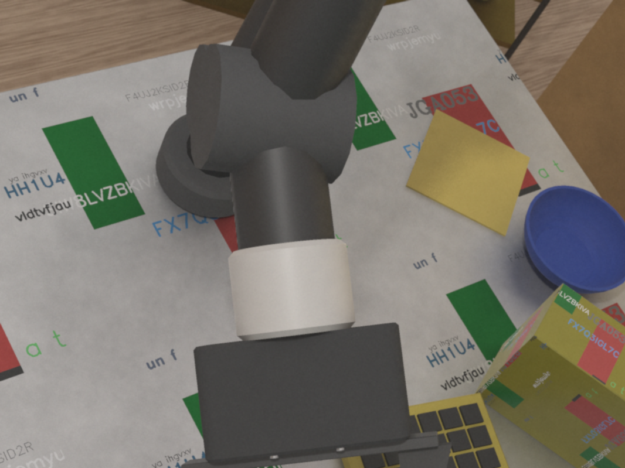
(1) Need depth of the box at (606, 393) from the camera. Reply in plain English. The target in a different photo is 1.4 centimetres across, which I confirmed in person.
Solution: About 92.2 centimetres from the camera.
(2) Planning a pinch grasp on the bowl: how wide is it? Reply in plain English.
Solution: I'd estimate 10.7 centimetres.
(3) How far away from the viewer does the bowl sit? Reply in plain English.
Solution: I'd estimate 112.7 centimetres.
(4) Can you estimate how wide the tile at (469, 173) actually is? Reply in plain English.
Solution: Probably around 9.9 centimetres.
